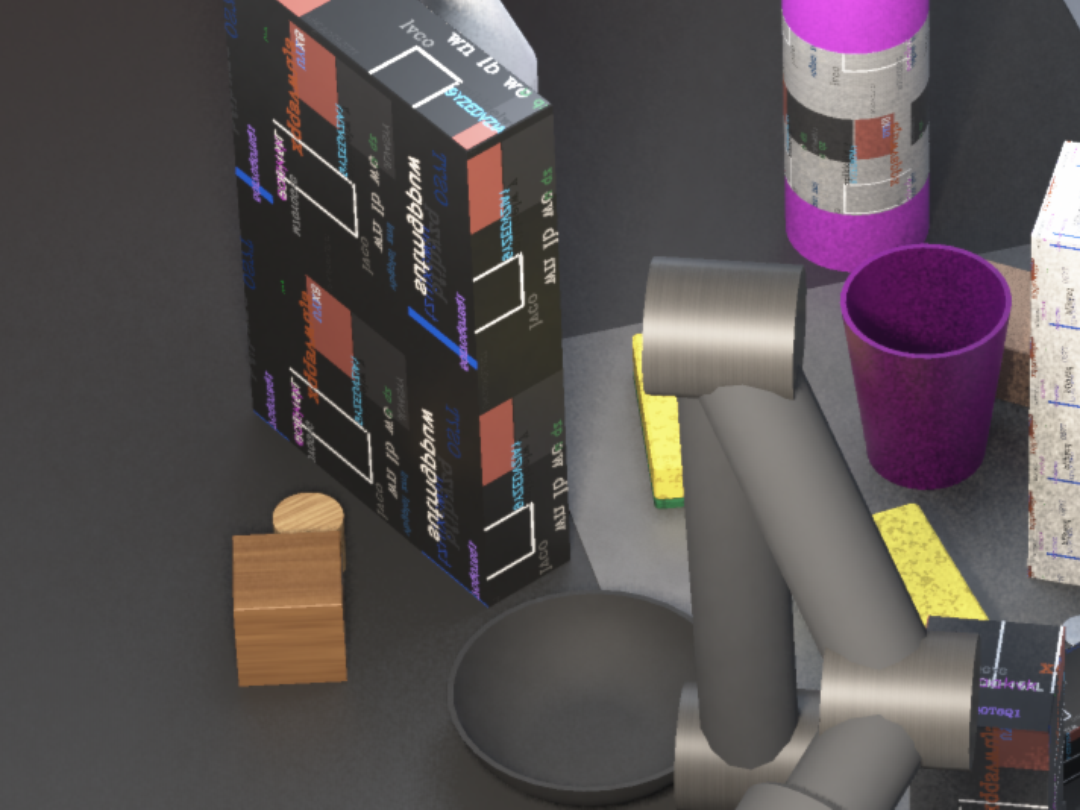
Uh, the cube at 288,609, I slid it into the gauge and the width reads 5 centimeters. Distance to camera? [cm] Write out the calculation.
Actual span = 5.0 cm (given)
Edges: (233, 611), (342, 605)
Apparent span = sqrt((342 - 233)^2 + (611 - 605)^2) = 109 px
Focal length: about 8530 px
Depth = focal length * actual span / apparent span = 8530 * 5.0 / 109 = 391.3 cm
